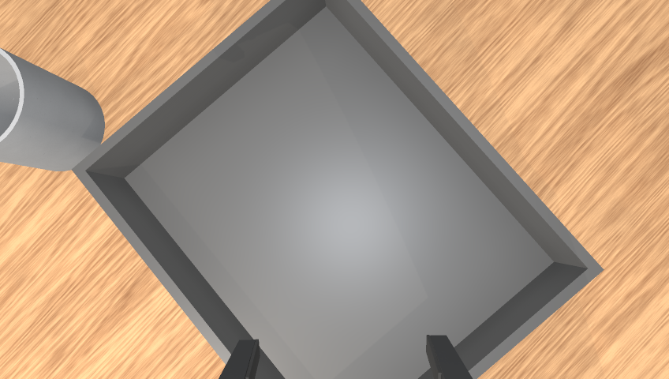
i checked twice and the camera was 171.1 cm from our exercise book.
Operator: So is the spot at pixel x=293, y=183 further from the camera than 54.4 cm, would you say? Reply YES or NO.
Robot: NO
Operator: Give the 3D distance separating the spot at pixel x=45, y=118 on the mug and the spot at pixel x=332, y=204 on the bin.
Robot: Looks like 22 cm.
